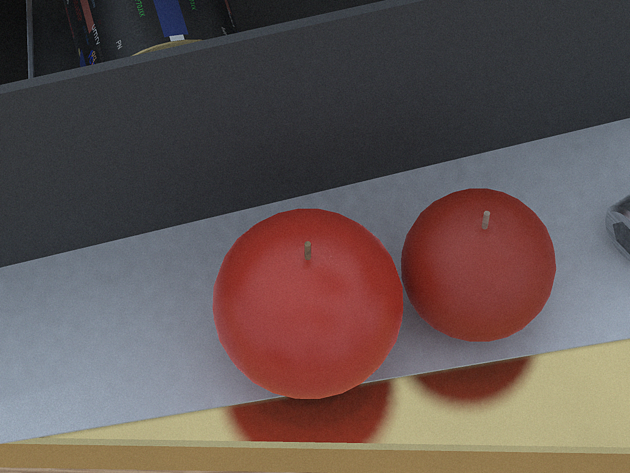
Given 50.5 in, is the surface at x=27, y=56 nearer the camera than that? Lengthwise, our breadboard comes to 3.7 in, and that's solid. yep
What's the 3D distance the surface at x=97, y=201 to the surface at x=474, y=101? 6.8 in
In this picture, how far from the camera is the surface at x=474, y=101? 27.2 in
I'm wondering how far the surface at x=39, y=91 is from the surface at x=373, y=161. 6.8 in
